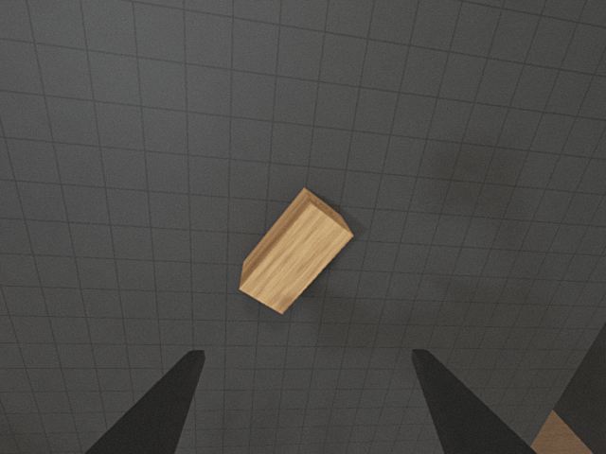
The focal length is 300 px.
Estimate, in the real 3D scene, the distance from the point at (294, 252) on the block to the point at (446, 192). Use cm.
Somewhere around 11.6cm.
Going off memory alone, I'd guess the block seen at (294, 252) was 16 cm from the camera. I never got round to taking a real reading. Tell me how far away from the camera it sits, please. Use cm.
Estimated at 17.2cm.
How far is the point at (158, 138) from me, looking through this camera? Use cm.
Depth: 17.4cm.
